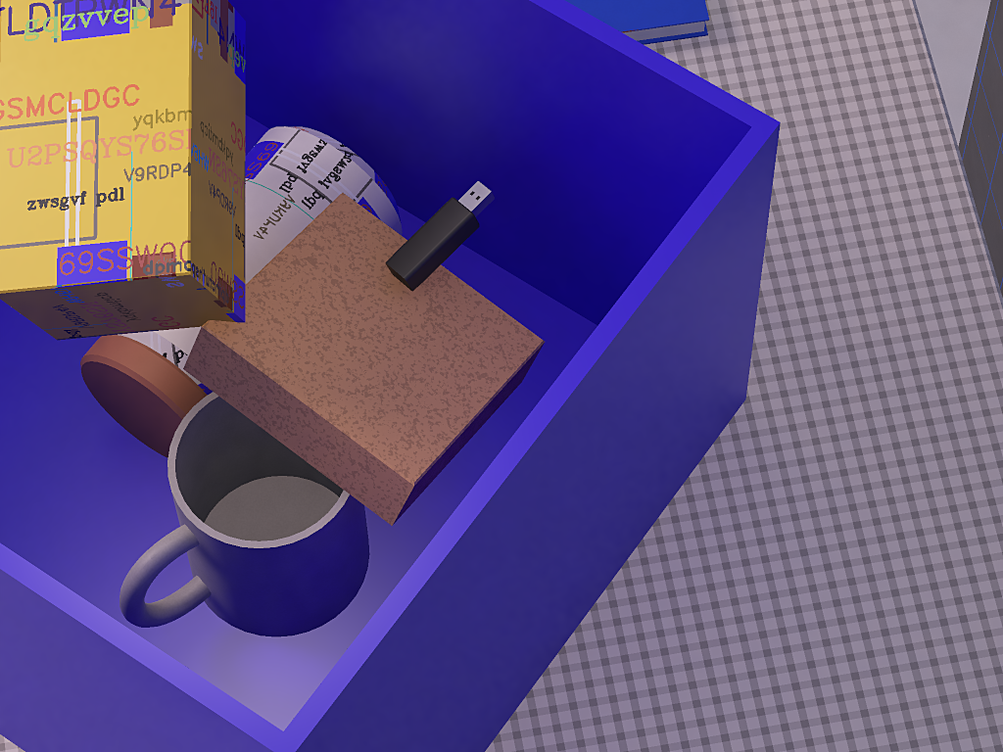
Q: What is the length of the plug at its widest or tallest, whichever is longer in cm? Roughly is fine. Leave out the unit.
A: 5
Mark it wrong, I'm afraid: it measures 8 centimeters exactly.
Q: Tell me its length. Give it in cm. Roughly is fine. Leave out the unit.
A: 8
